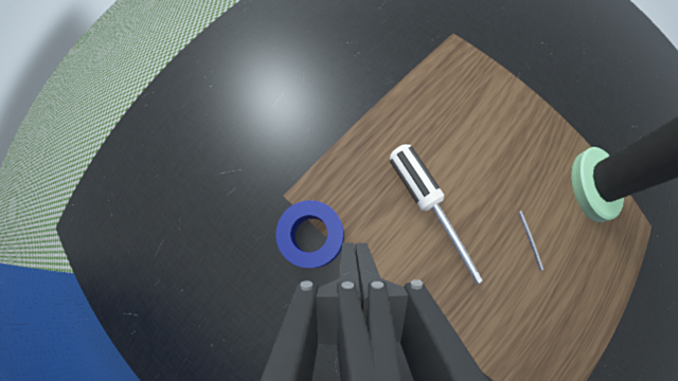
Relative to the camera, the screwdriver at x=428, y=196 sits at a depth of 22.3cm.
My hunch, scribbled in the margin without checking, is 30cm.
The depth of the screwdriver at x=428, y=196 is 22.3cm.
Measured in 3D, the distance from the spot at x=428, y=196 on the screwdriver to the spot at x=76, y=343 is 53.8cm.
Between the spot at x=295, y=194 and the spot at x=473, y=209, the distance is 17.1cm.
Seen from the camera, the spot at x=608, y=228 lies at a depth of 21.7cm.
